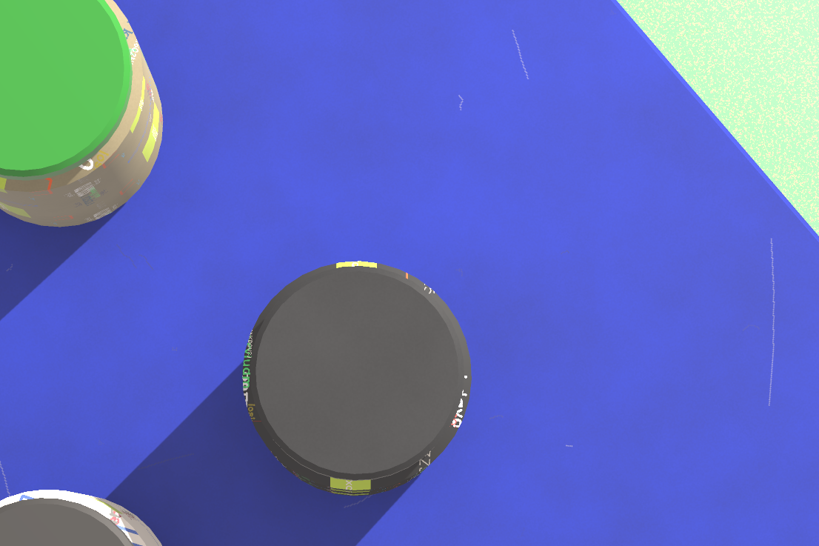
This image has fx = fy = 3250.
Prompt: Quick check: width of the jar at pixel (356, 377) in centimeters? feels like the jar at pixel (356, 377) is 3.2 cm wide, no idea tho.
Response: The jar at pixel (356, 377) measures 7.9 cm across.

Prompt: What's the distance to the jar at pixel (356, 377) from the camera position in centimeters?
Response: Relative to the camera, the jar at pixel (356, 377) sits at a depth of 109.9 cm.

